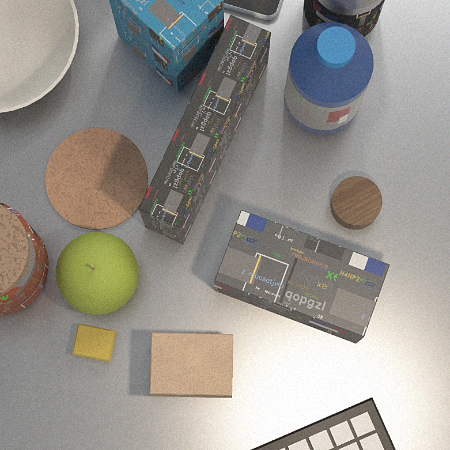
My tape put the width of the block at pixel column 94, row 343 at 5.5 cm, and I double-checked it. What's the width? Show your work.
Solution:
Real span = 5.5 cm (given)
Answer: 5.5 cm
